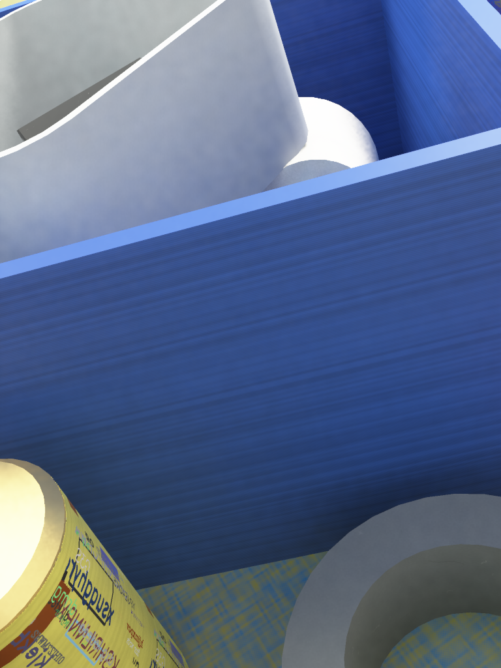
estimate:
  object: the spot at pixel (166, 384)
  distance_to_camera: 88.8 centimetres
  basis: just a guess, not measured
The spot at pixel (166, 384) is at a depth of 24 centimetres.
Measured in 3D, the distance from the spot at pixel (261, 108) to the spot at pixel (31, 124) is 9.6 centimetres.
